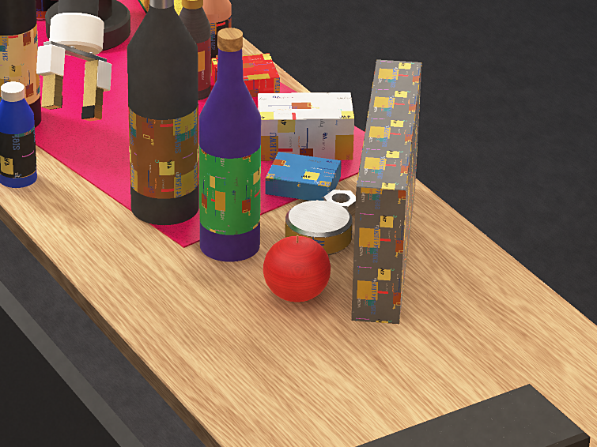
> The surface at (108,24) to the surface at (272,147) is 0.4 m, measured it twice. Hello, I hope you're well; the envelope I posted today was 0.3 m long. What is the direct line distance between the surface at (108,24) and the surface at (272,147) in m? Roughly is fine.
0.4 m
